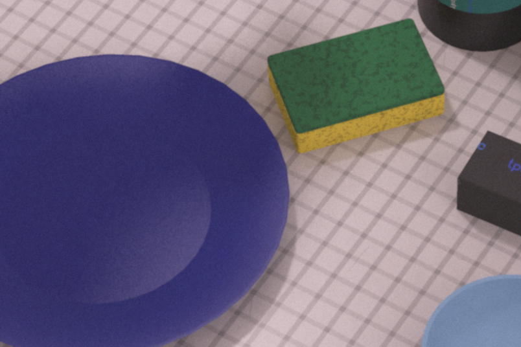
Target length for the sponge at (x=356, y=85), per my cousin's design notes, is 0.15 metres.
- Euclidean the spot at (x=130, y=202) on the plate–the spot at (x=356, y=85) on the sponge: 0.17 metres
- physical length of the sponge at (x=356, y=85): 0.11 metres
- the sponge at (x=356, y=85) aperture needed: 0.07 metres
